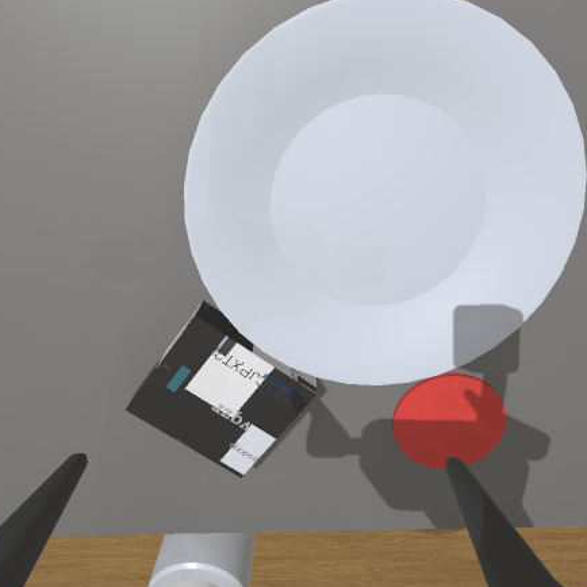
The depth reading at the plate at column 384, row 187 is 301 mm.
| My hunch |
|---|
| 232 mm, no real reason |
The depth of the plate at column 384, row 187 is 301 mm.
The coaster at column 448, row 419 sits 369 mm from the camera.
